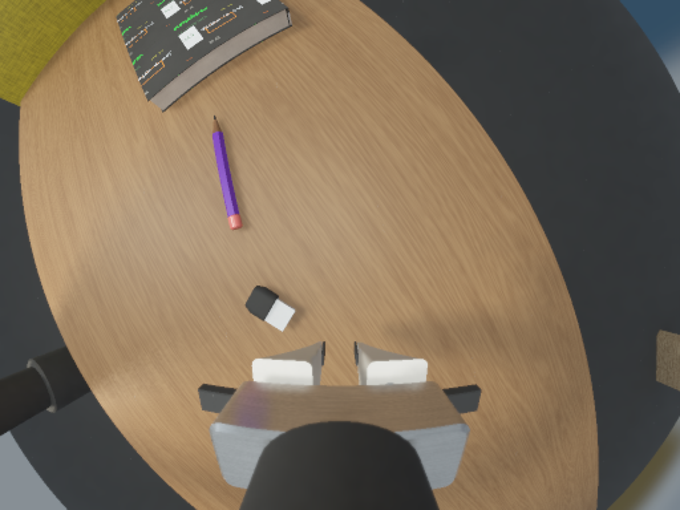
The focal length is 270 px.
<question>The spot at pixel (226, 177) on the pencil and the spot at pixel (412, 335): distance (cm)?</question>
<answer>19.4</answer>
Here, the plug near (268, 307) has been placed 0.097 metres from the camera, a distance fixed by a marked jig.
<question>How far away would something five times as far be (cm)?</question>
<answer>48.5</answer>
